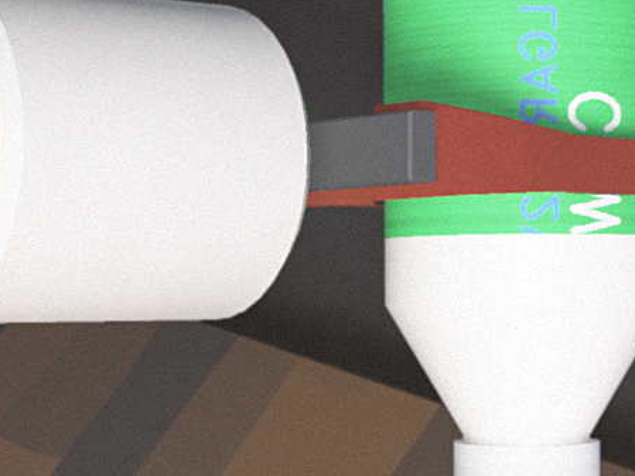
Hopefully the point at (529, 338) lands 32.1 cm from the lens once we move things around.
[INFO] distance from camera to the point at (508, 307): 39.4 cm
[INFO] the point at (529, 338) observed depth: 39.7 cm
